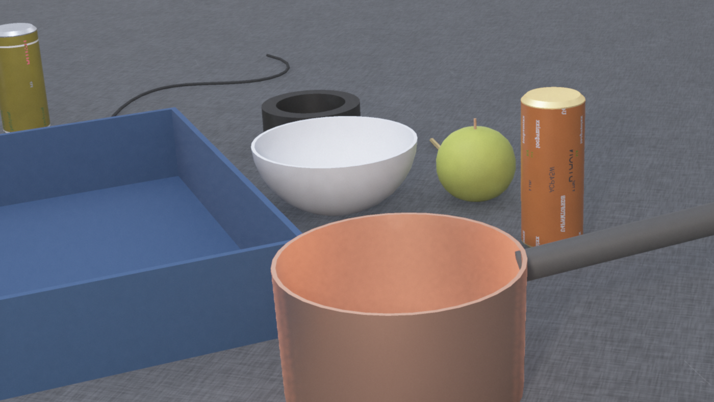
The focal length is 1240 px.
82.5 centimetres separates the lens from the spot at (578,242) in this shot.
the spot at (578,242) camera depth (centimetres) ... 82.5
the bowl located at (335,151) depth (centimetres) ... 125
